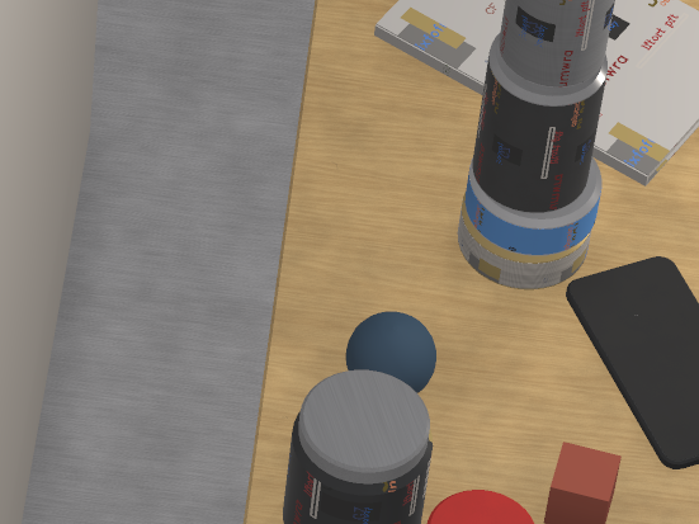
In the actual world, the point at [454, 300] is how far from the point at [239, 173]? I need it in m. They're about 0.9 metres apart.
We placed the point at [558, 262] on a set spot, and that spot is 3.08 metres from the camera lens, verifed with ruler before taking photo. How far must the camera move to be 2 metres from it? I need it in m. That would be 1.08 metres.
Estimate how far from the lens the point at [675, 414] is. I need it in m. The depth is 3.03 metres.
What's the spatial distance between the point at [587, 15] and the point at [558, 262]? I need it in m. It comes to 0.22 metres.
